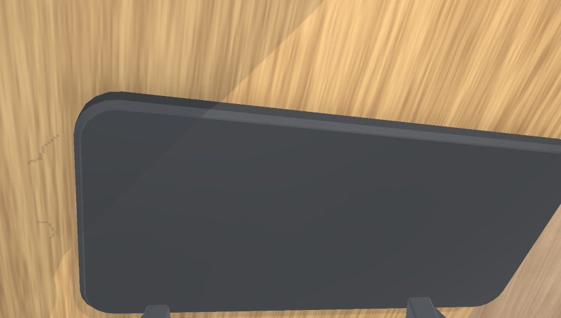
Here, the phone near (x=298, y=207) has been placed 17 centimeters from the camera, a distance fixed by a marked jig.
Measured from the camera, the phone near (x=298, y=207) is 17 centimeters away.
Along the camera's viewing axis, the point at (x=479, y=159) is 17 centimeters out.
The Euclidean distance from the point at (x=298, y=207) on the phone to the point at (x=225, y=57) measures 6 centimeters.
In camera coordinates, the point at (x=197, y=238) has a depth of 17 centimeters.
